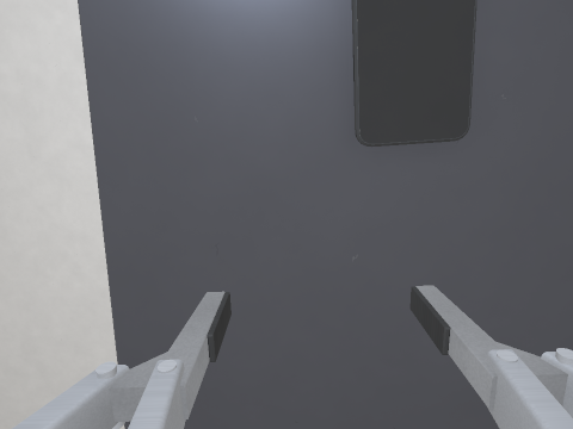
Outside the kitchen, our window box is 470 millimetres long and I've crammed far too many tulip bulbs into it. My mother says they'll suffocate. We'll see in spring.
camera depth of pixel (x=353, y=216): 236 millimetres
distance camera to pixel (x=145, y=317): 263 millimetres
